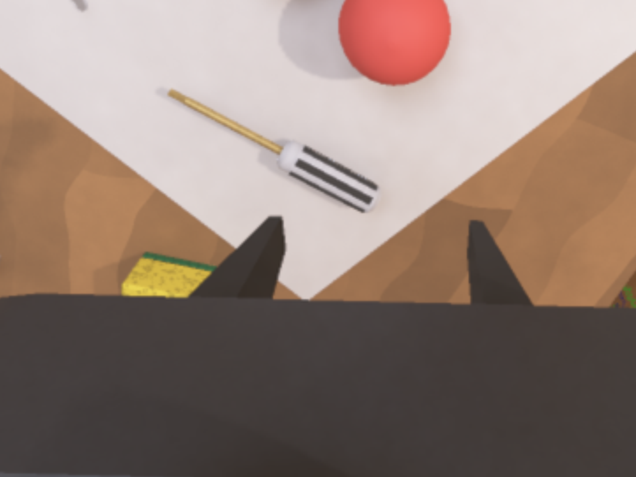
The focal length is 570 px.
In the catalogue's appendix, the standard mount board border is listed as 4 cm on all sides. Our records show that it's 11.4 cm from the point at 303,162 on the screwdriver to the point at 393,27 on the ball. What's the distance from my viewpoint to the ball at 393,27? 25.1 cm
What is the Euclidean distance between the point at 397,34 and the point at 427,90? 7.7 cm
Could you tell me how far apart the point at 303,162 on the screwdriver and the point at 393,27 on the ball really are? 11.4 cm
